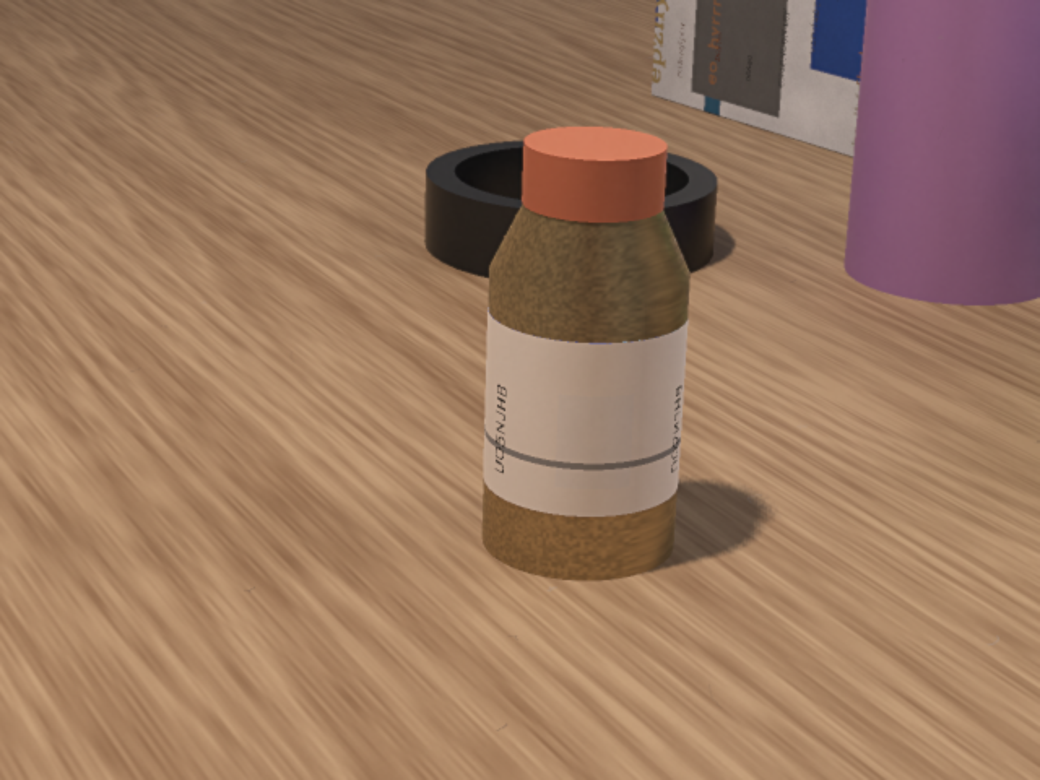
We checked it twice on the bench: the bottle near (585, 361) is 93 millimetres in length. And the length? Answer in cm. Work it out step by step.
True size ≈ 9.3 cm (from the question)
Answer: 9.3 cm
